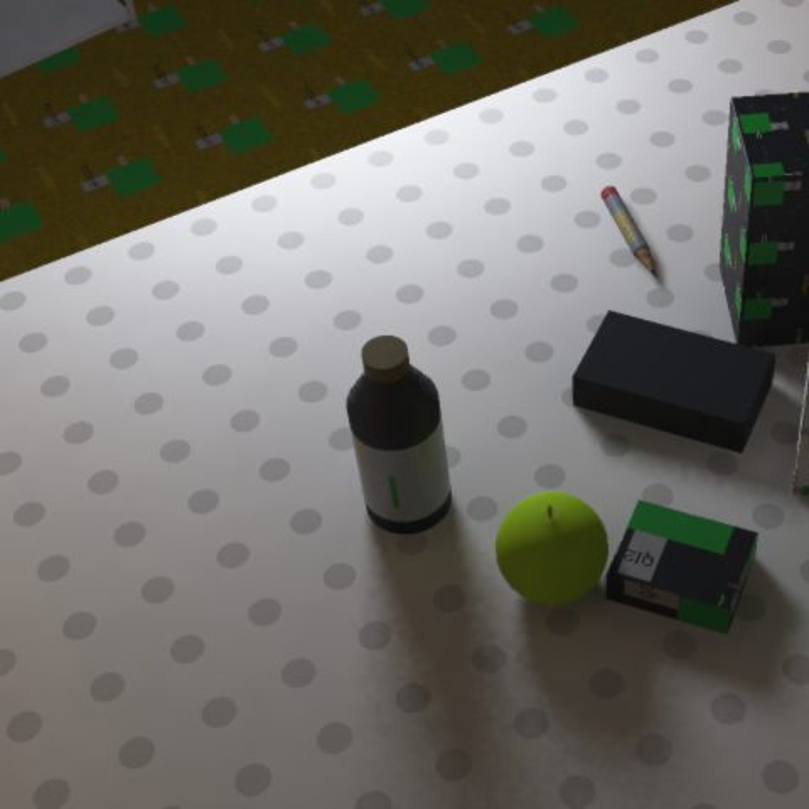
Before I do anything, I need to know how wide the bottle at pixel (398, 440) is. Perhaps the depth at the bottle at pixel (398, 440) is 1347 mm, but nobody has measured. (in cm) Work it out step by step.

Depth ~ 101.1 cm
Edges: (352, 442), (442, 426)
Size in the image = sqrt((442 - 352)**2 + (442 - 426)**2) = 91 px
Focal length ~ 1530 px
Physical size = depth * size in the image / focal length = 101.1 * 91 / 1530 = 6.0 cm
